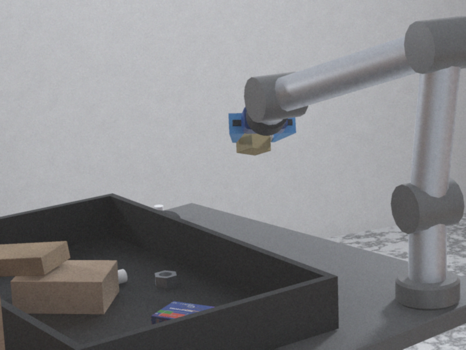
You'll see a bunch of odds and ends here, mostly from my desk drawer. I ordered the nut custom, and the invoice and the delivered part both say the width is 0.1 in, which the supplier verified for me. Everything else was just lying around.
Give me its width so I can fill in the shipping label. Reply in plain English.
0.1 in can't be right. It looks like about 0.1 ft.
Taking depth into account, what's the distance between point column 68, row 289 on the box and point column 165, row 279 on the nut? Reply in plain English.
Looks like 0.5 ft.
